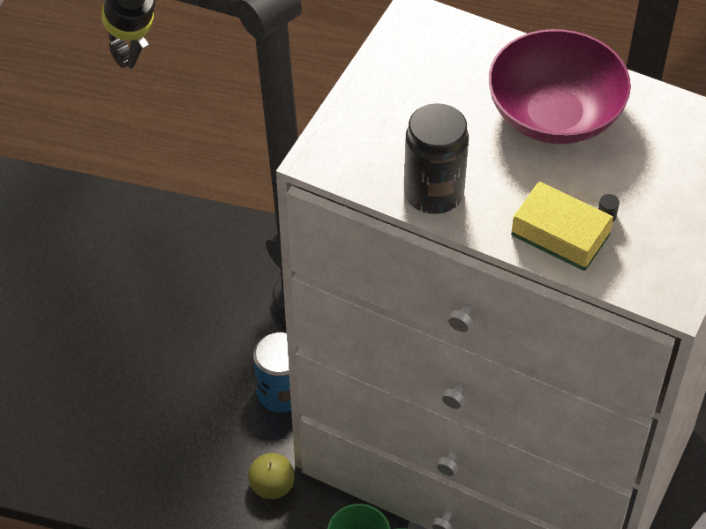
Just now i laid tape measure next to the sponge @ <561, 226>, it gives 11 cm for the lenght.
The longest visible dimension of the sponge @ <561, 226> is 11 cm.
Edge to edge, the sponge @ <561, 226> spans 7 cm.
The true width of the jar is 7 cm.
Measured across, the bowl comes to 18 cm.
